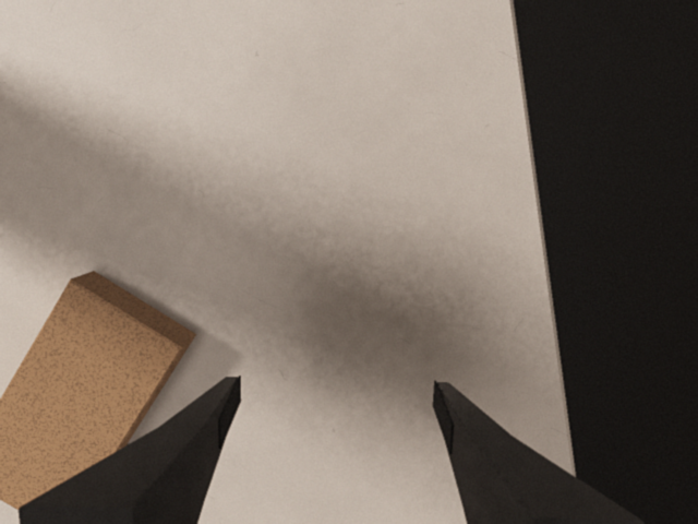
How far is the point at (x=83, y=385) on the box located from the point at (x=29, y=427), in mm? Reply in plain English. Between the point at (x=83, y=385) on the box and the point at (x=29, y=427), the distance is 28 mm.
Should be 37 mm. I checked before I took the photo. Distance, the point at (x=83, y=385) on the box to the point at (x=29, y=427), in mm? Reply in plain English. The Euclidean distance from the point at (x=83, y=385) on the box to the point at (x=29, y=427) measures 37 mm.
